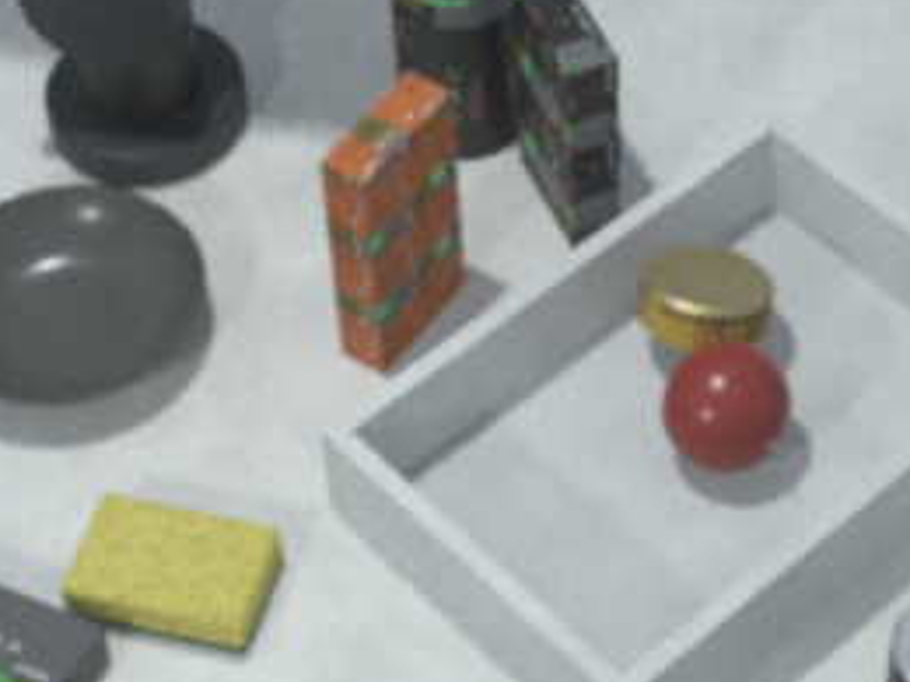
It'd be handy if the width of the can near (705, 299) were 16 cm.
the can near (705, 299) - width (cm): 8
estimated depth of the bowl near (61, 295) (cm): 191
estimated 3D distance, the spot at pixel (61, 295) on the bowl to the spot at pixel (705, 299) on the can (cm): 42
